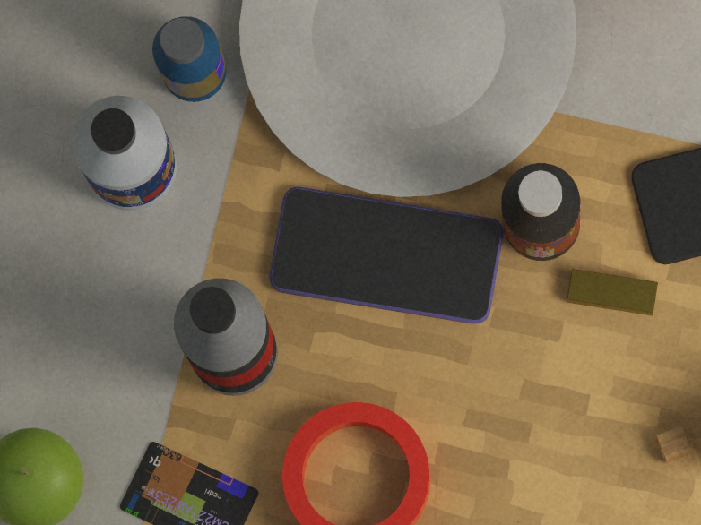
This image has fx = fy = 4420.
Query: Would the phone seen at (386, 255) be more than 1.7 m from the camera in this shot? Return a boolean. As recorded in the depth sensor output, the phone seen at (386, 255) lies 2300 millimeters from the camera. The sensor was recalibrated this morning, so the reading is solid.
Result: true
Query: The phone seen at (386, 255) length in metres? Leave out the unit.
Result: 0.12
